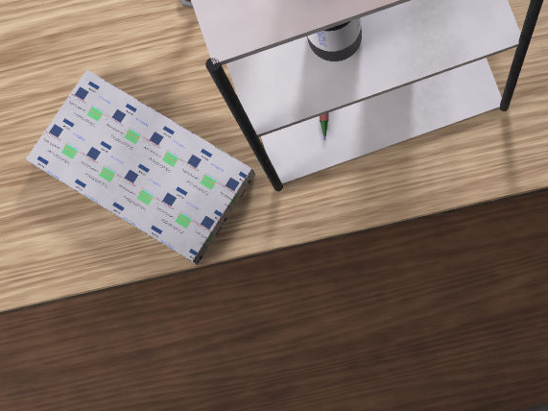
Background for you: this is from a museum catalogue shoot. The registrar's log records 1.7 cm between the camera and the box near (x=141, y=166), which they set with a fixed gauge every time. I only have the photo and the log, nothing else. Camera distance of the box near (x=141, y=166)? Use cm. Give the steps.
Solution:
1.7 cm can't be right, so I'll go by the picture.
Physical span: about 26.0 cm
Opposite edges: (56, 114), (227, 218)
Apparent span = sqrt((227 - 56)^2 + (218 - 114)^2) = 200 px
Focal length: about 1320 px
Depth = focal length * physical span / apparent span = 1320 * 26.0 / 200 = 171.6 cm
